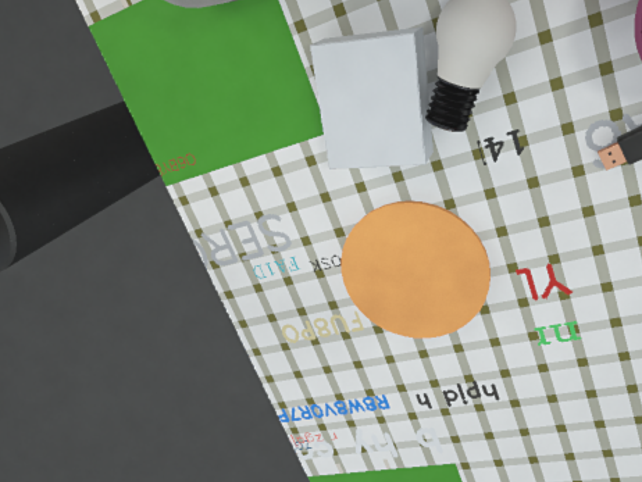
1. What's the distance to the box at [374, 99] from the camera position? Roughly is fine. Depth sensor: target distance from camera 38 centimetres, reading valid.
38 centimetres
